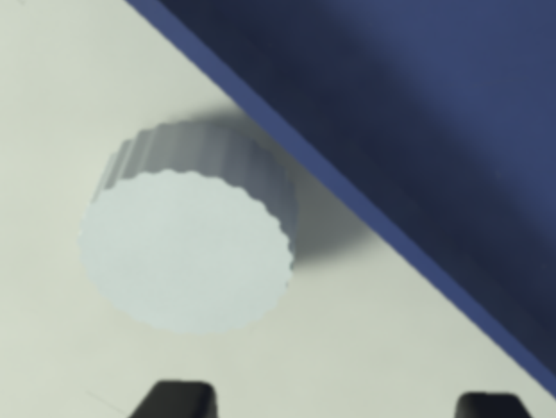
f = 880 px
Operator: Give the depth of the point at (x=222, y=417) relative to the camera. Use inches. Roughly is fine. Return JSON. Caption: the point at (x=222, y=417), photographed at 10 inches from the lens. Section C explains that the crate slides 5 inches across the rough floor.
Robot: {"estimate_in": 10}
